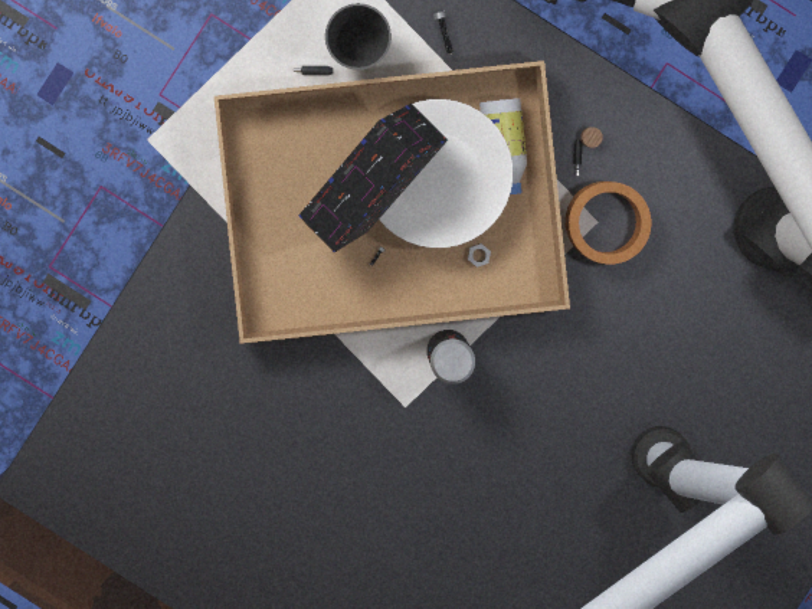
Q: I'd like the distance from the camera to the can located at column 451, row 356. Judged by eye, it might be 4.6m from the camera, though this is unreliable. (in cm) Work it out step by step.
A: Real size ≈ 5.3 cm
Endpoints: (429, 363), (472, 349)
Apparent size = √((472 - 429)² + (363 - 349)²) = 45 px
Focal length ≈ 2040 px
Depth = focal length × real size / apparent size = 2040 × 5.3 / 45 = 240.3 cm
